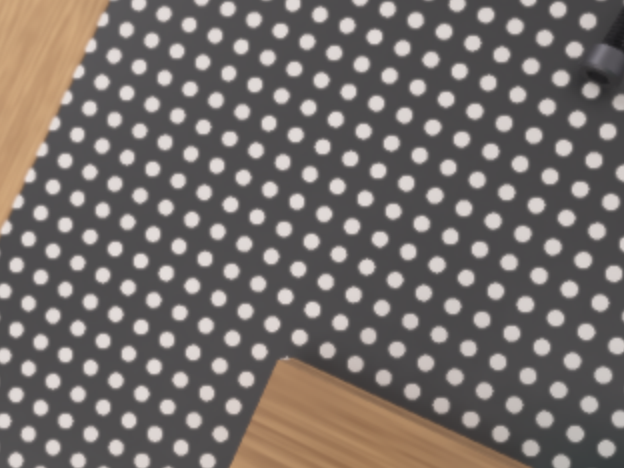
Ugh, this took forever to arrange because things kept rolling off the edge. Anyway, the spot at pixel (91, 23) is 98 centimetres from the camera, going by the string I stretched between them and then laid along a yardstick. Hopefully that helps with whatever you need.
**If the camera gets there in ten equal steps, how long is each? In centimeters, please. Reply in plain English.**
It works out to 9.8 cm.

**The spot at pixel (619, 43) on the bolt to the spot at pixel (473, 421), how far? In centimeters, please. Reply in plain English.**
13.2 cm

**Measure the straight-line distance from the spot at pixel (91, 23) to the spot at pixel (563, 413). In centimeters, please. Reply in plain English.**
84.7 cm

